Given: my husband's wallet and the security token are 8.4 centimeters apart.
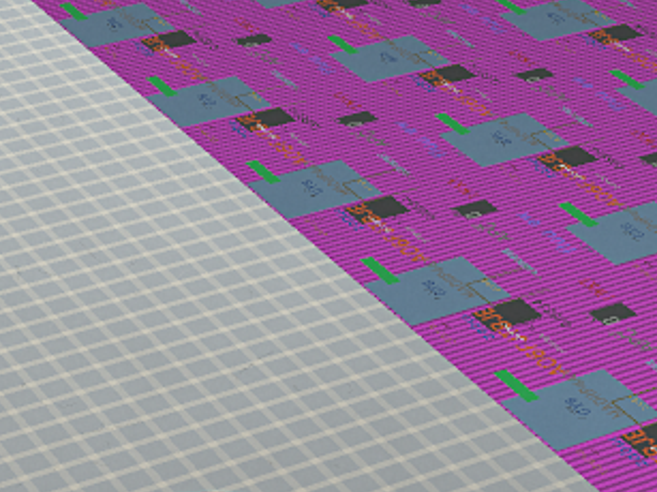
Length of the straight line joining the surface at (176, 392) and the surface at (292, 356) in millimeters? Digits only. 63
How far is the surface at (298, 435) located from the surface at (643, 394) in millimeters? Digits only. 1477
